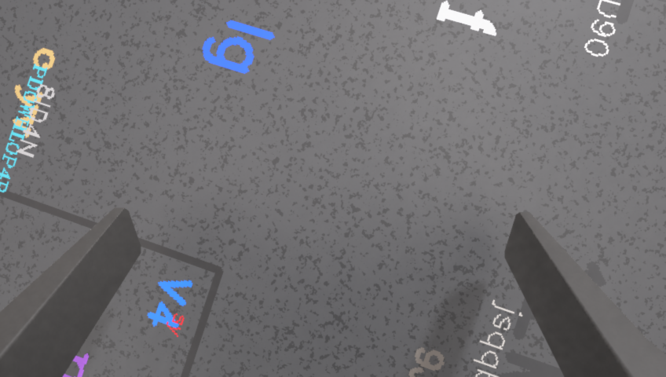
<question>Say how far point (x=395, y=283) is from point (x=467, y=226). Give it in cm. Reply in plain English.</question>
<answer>Close to 2.7 cm.</answer>
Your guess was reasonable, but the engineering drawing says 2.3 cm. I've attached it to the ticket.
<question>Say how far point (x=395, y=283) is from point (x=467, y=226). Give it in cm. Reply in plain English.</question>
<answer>Using the given value, 2.3 cm.</answer>
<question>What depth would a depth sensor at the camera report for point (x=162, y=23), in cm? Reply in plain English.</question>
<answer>The depth is 10.5 cm.</answer>
